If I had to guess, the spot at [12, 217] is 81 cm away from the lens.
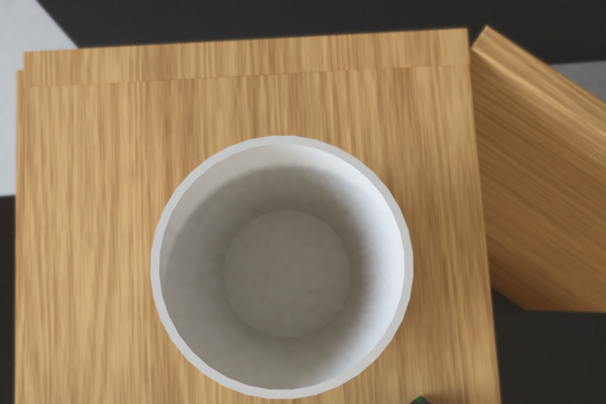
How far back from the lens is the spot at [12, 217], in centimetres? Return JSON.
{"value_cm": 83.1}
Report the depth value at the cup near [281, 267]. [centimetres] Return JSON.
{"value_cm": 30.9}
